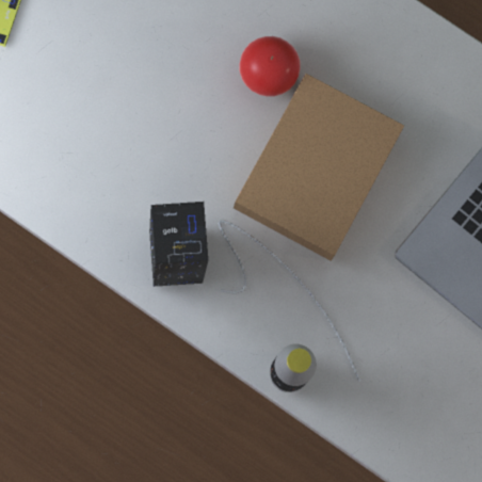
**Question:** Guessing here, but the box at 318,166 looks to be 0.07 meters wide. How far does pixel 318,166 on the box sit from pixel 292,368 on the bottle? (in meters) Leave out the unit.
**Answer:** 0.31

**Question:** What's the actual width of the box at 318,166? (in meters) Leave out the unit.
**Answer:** 0.15

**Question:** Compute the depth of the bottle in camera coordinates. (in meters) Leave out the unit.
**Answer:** 2.39

